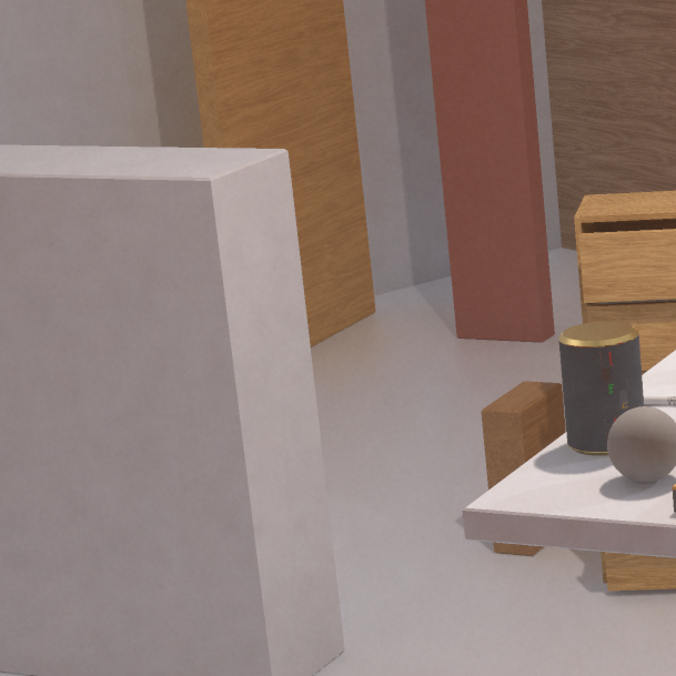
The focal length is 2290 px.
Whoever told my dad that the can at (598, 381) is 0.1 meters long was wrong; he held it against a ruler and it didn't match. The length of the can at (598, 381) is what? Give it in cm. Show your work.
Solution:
Distance from the camera ≈ 209.8 cm
Edge pixels: (597, 322), (607, 454)
Size in the image = √((607 - 597)² + (454 - 322)²) = 132 px
True size = distance from the camera · size in the image / focal length = 209.8 · 132 / 2290 = 12.1 cm
